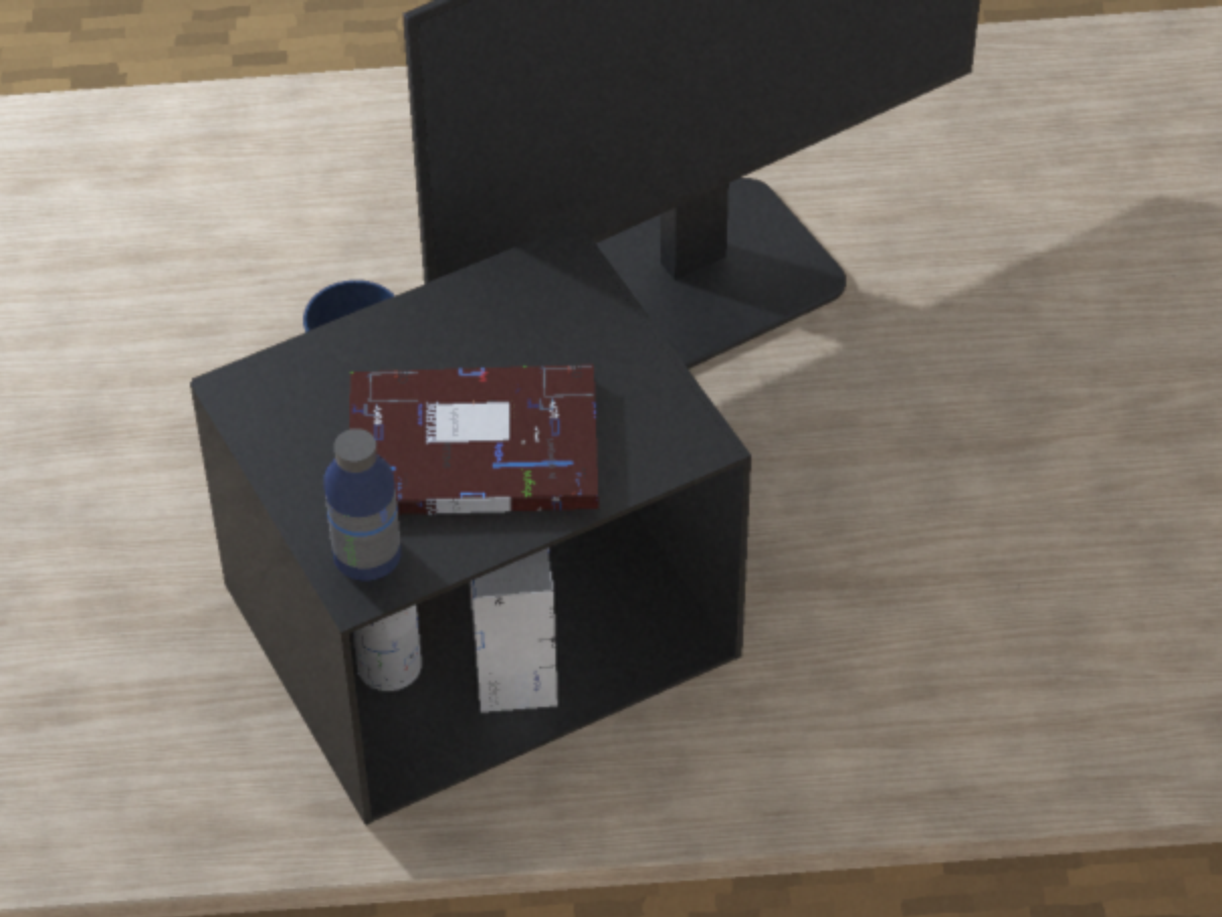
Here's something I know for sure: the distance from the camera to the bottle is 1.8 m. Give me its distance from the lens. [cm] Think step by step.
Distance = 180.0 cm (given)
So the depth is 180.0 cm.
